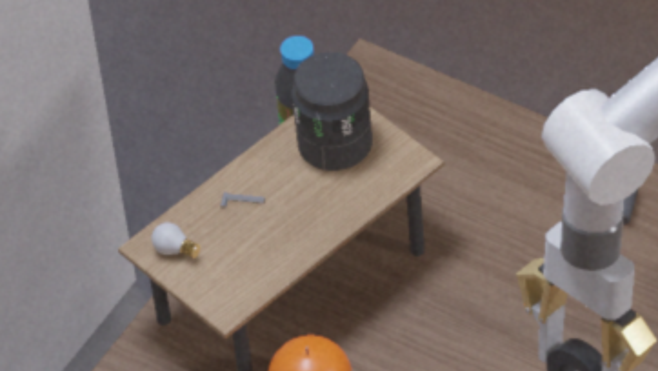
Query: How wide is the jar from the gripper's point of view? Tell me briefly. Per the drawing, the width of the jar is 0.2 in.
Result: About 0.2 ft, going by the photo. Is 0.2 in a typo?
